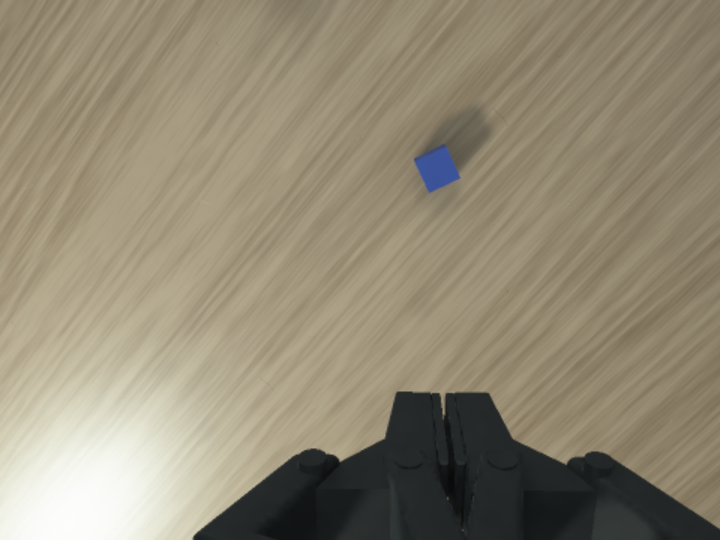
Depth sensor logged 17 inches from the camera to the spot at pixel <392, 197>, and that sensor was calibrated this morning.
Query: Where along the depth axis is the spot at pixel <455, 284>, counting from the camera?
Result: That's 17.5 inches.
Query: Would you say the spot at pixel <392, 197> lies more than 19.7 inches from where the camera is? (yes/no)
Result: No
